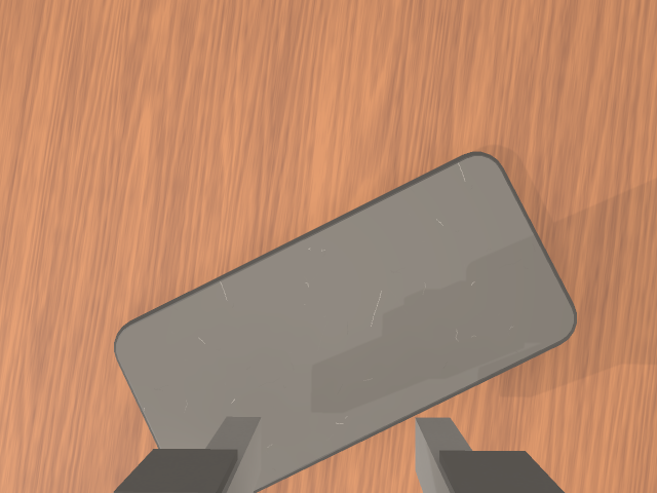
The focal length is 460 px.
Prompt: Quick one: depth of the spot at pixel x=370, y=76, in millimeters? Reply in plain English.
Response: 171 millimeters or so.

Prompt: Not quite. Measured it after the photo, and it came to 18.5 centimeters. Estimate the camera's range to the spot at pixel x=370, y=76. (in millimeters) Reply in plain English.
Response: According to the information above, 185 millimeters.

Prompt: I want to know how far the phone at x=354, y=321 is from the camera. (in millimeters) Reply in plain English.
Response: That's 174 millimeters.

